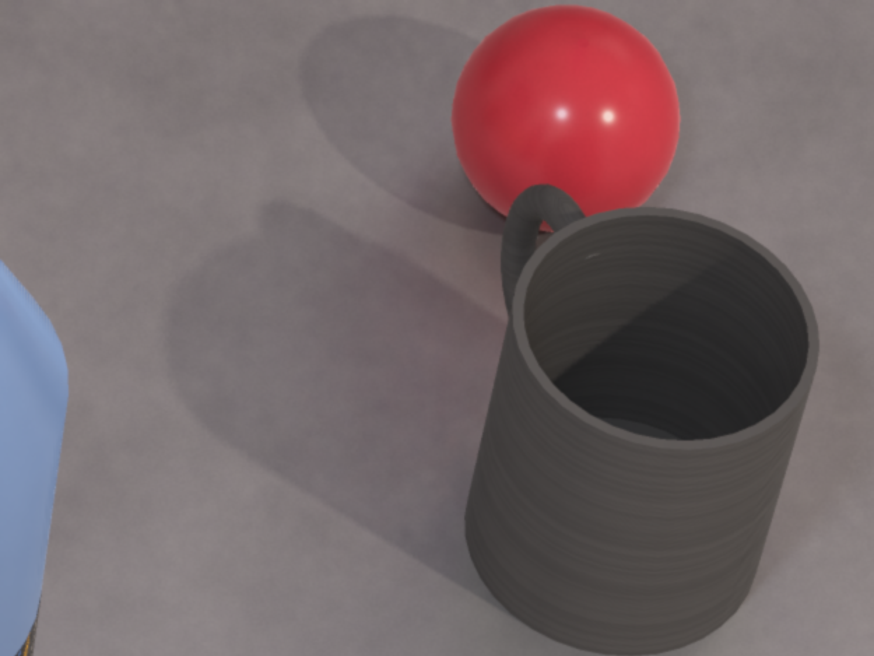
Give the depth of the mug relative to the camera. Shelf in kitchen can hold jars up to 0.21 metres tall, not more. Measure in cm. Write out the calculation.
True size ~ 12.6 cm
Endpoints: (590, 650), (677, 210)
Apparent size = sqrt((677 - 590)**2 + (650 - 210)**2) = 449 px
Focal length ~ 5930 px
Depth = focal length * true size / apparent size = 5930 * 12.6 / 449 = 166.4 cm
